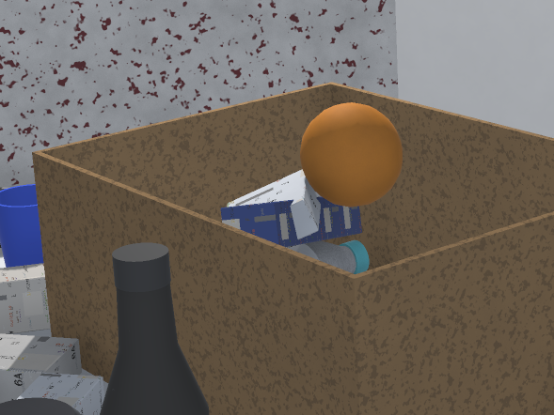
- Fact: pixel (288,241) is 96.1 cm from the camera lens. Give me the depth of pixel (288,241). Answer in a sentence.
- The depth of pixel (288,241) is 96.1 cm.
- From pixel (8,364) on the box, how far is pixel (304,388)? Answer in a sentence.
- Measured point to point, pixel (8,364) on the box and pixel (304,388) are 22.4 cm apart.
